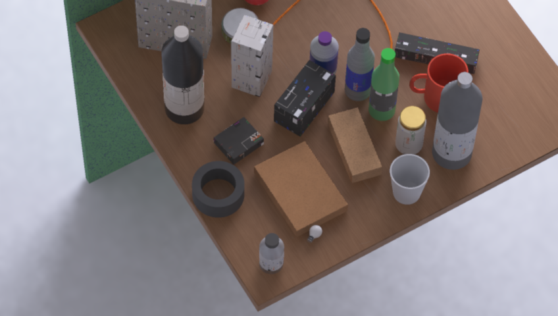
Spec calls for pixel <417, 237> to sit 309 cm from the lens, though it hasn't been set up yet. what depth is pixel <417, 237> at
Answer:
Approximately 554 cm.
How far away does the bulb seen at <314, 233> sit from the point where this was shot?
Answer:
Approximately 465 cm.
